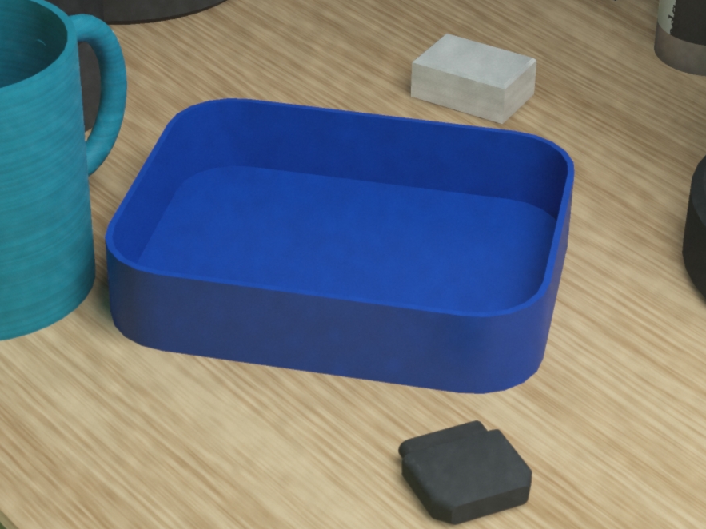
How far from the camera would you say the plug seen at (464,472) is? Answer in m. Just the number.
0.59
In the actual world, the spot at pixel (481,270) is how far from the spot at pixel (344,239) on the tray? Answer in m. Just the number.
0.05
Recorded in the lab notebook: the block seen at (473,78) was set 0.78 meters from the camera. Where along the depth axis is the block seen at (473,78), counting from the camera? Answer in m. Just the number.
0.78
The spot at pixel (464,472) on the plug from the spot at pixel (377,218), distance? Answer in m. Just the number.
0.16
